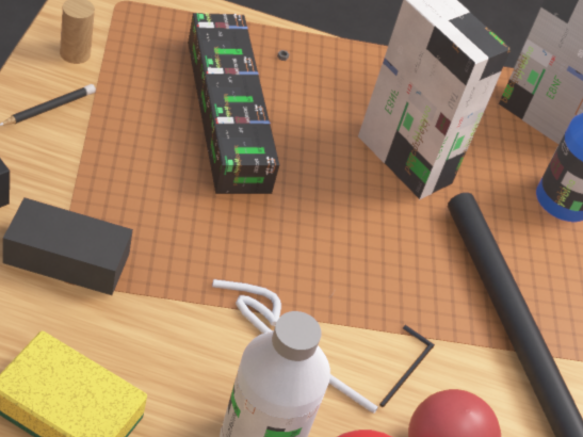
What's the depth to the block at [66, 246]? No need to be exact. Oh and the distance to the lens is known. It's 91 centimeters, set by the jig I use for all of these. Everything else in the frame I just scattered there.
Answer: 91 centimeters
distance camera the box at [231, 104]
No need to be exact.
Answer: about 104 centimeters
